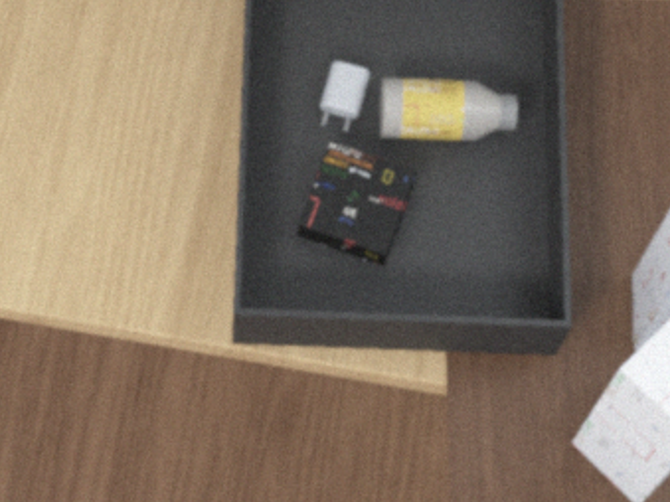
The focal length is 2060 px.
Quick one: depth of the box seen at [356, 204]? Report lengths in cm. 166
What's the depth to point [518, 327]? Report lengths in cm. 159
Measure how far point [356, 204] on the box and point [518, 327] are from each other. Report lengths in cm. 17
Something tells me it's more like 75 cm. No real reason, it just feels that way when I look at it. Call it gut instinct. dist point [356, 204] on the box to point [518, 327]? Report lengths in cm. 17
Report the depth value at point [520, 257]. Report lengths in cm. 168
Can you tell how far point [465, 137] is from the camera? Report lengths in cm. 169
